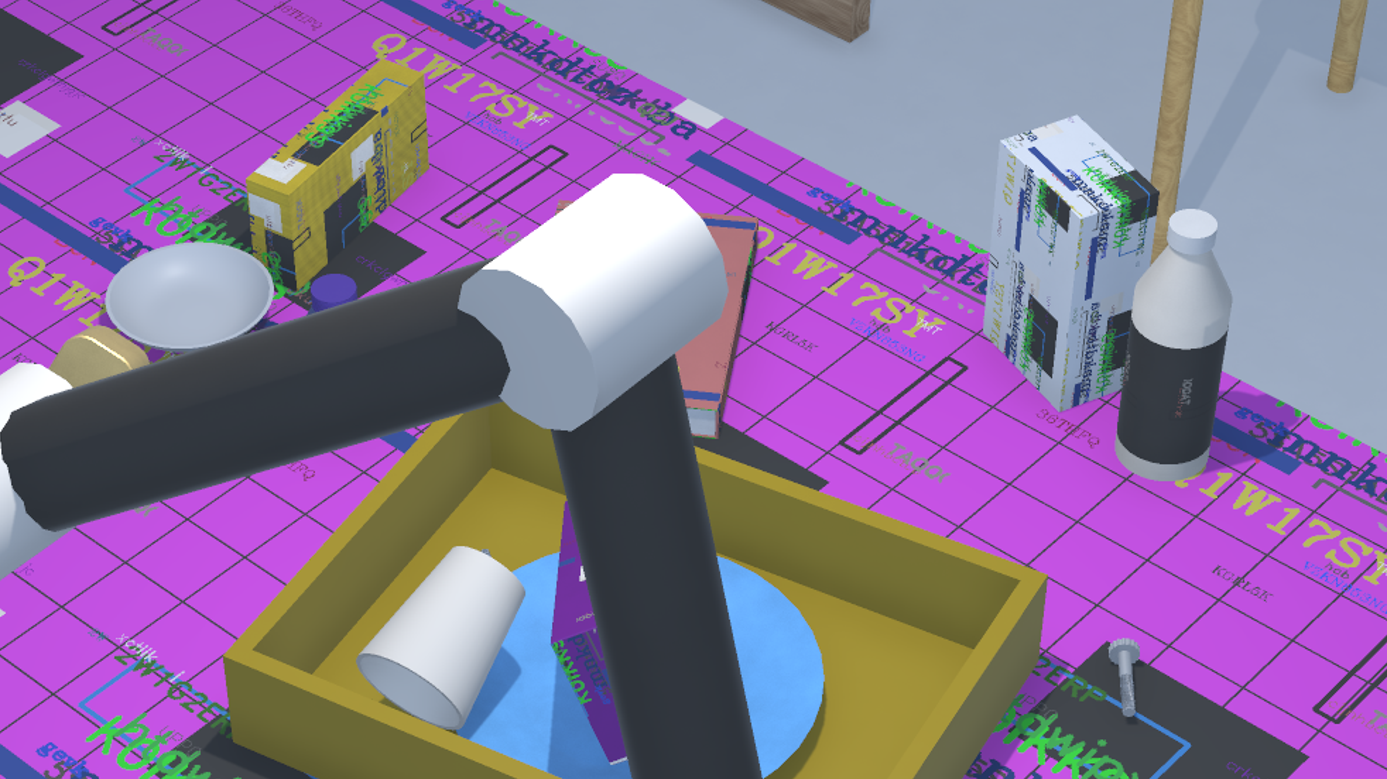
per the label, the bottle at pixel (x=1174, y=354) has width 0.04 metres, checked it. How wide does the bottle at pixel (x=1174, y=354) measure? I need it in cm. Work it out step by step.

True span ≈ 4.0 cm (from the question)
There's nothing to calculate: the width is 4.0 cm.
